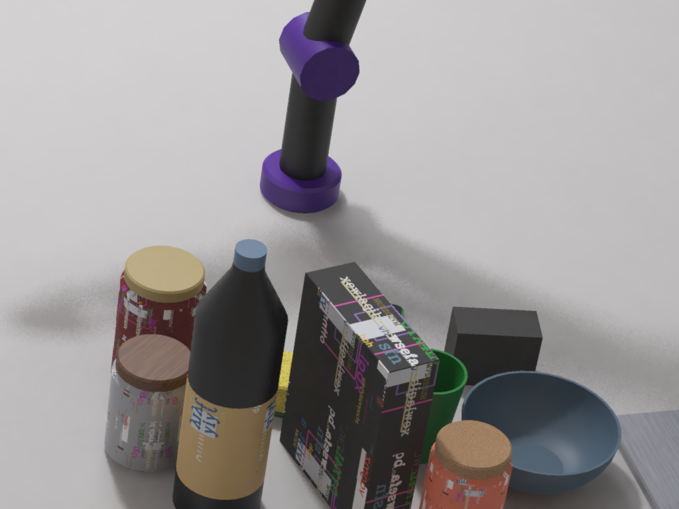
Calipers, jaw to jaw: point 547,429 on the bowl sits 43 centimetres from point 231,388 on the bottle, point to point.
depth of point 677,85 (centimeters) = 338
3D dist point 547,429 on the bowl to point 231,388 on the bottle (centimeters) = 43
